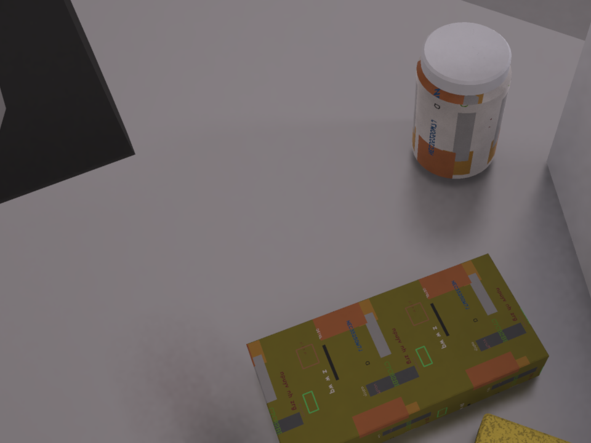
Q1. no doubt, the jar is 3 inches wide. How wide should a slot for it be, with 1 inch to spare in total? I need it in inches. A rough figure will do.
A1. 4 inches

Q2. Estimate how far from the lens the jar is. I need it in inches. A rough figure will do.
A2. 22 inches

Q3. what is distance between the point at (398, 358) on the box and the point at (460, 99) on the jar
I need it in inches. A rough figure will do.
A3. 8 inches

